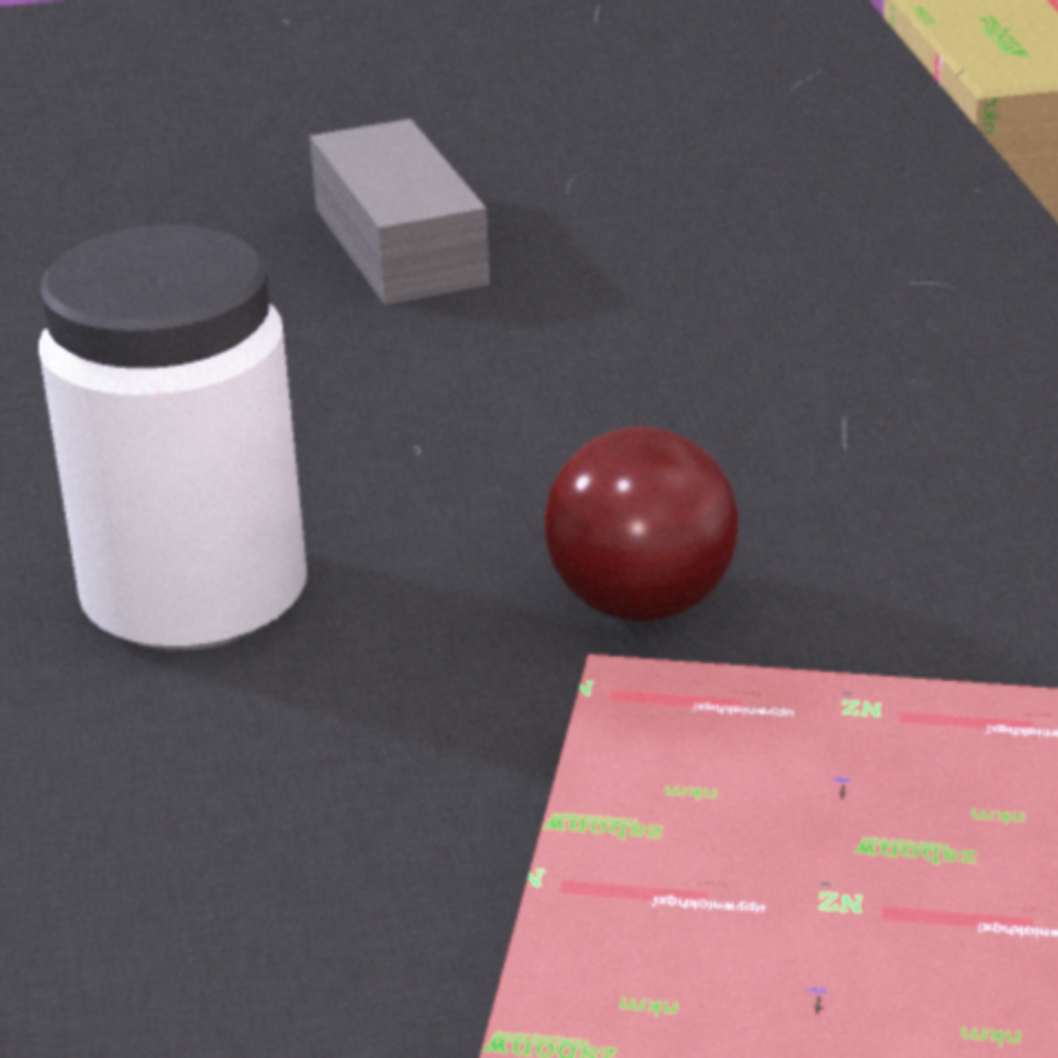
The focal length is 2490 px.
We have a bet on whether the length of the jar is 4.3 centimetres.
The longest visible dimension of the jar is 12 centimetres.
